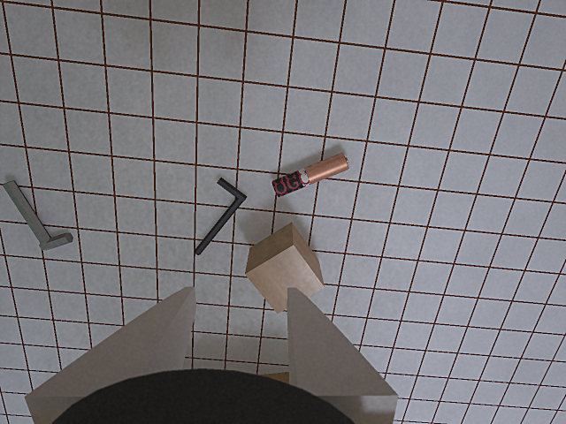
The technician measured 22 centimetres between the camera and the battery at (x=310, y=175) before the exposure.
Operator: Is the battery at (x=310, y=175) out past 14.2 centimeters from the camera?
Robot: Yes
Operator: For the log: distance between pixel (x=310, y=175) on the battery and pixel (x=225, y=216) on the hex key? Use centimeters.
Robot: 6.7 centimeters
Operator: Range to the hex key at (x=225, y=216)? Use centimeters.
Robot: 23.8 centimeters
